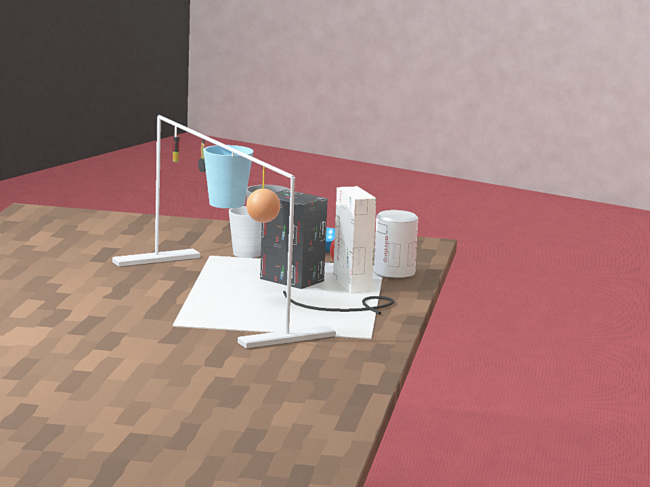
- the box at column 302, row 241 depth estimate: 3.16 m
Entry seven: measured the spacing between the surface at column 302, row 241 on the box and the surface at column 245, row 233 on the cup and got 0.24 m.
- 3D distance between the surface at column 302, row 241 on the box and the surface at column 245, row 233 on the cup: 0.24 m
